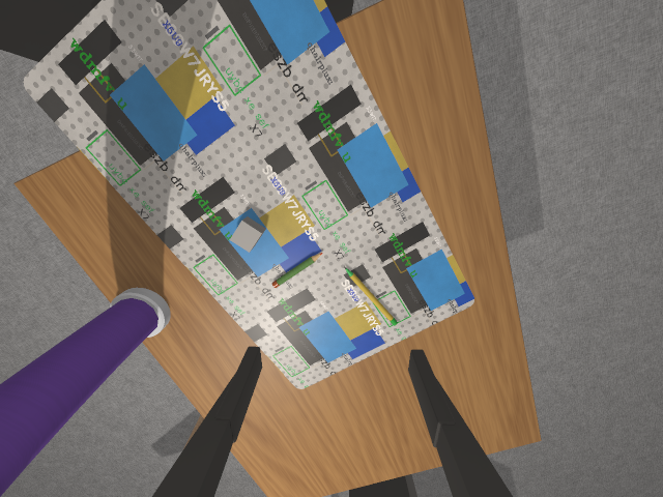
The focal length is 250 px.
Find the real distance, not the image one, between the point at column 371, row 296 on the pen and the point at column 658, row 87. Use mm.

Measured point to point, the point at column 371, row 296 on the pen and the point at column 658, row 87 are 1537mm apart.

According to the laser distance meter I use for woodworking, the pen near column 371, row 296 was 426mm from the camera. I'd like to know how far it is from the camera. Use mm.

The distance from the camera to the pen near column 371, row 296 is 426mm.

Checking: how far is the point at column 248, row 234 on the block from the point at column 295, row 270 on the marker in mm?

The vector from the point at column 248, row 234 on the block to the point at column 295, row 270 on the marker has a length of 93mm.

